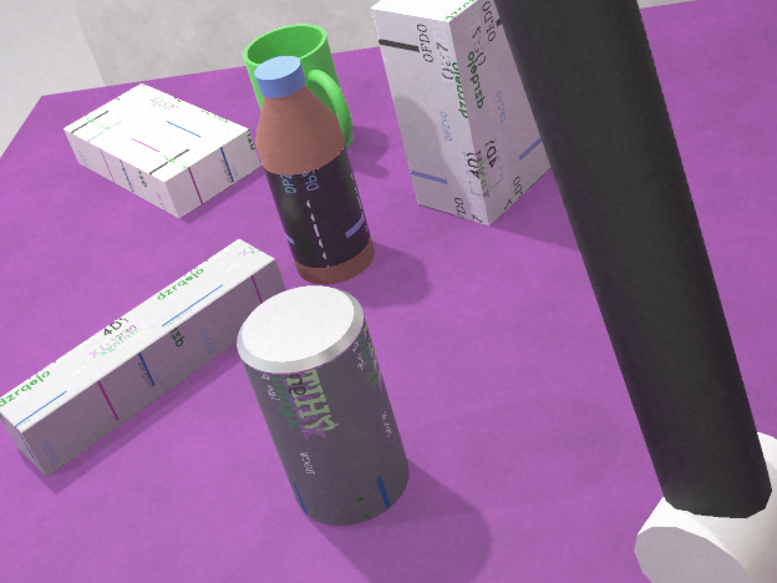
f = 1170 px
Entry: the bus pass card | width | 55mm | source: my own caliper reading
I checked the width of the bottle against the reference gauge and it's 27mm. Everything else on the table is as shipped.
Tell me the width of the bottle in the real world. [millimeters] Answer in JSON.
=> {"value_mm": 27}
